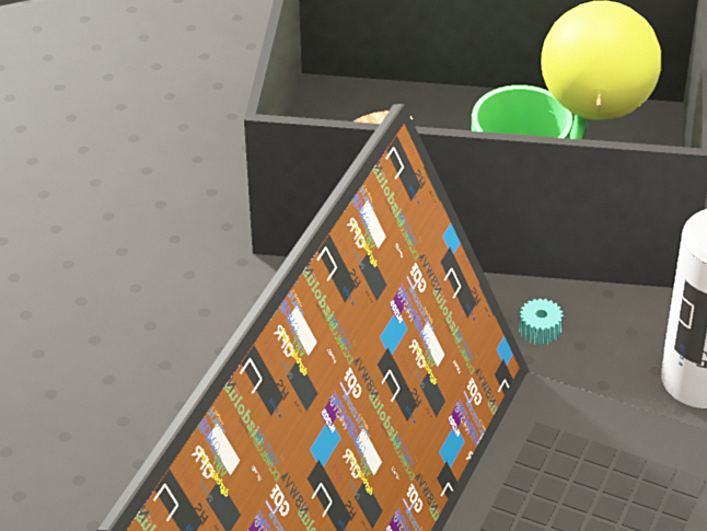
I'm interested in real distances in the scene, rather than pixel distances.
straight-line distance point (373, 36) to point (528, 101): 161 mm.
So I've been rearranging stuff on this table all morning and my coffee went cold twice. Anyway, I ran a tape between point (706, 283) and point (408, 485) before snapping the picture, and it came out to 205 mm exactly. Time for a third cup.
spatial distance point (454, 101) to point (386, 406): 379 mm.
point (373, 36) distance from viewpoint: 1372 mm.
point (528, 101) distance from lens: 1268 mm.
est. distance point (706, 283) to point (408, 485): 205 mm.
